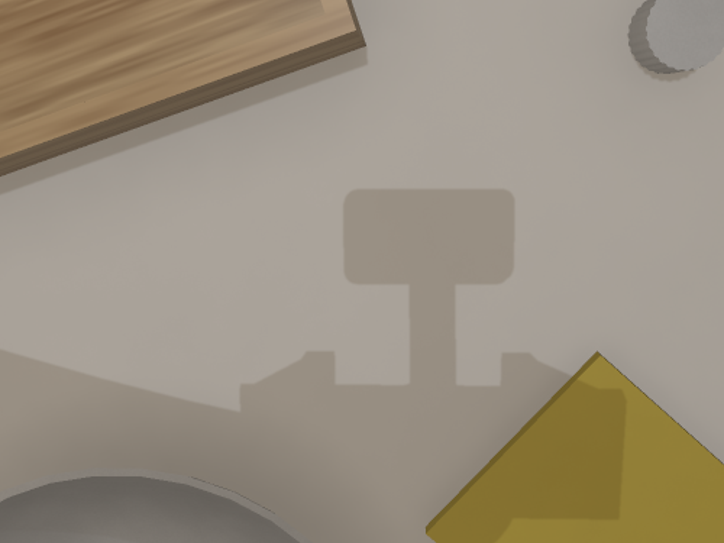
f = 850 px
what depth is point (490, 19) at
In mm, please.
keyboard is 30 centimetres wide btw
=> Approximately 305mm.
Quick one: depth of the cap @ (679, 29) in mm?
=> Approximately 278mm.
